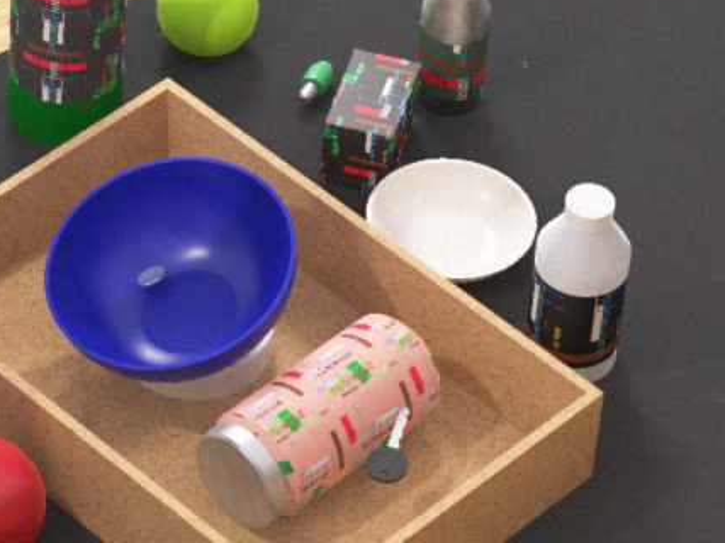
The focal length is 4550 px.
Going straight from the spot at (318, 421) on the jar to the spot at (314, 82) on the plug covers 0.37m.
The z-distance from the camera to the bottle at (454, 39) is 3m.
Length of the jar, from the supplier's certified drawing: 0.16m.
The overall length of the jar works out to 0.16m.
